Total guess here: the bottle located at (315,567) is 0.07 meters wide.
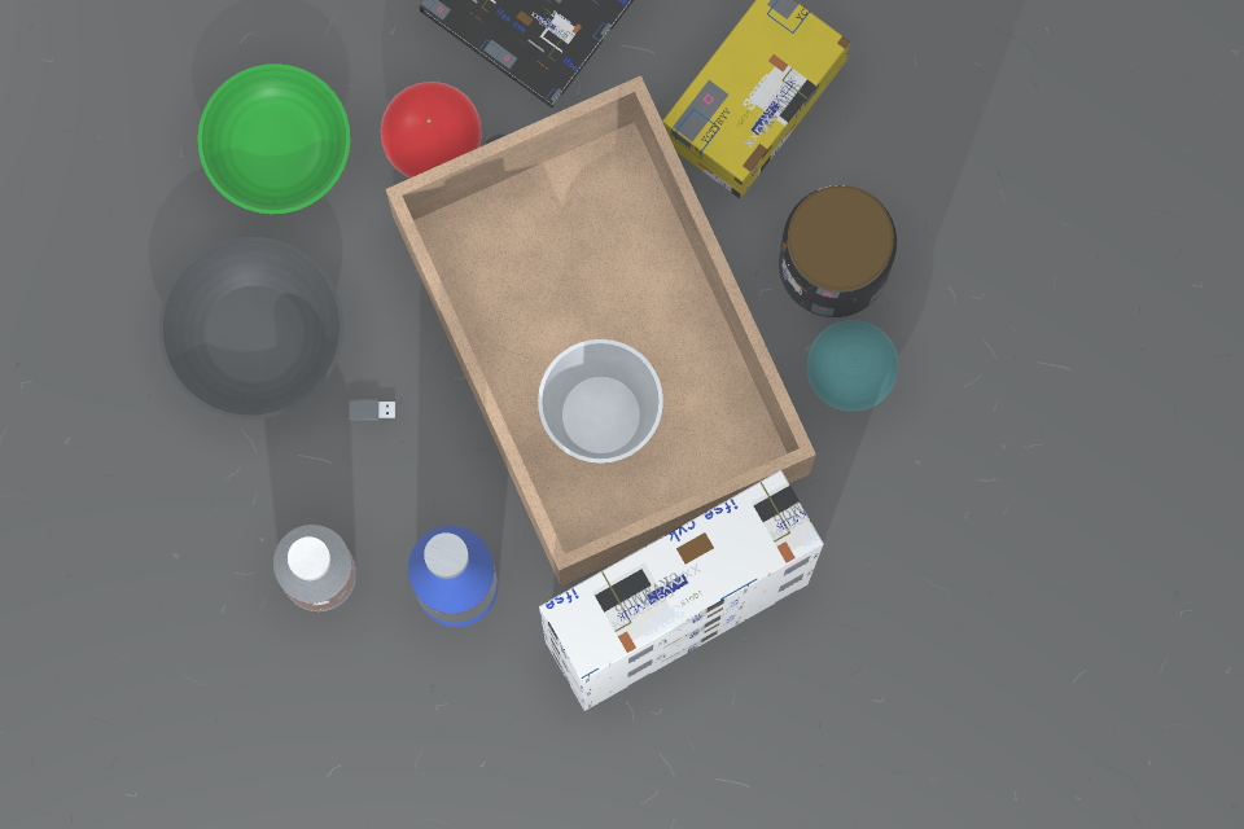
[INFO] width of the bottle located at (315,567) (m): 0.05
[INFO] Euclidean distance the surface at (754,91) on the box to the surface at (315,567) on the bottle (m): 0.47
